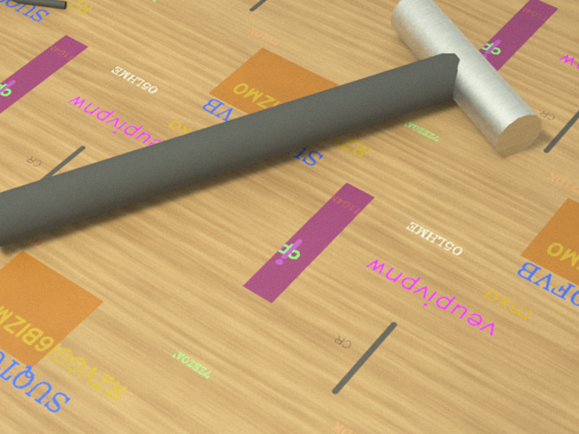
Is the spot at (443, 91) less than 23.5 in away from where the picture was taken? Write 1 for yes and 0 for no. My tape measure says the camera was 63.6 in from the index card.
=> 0
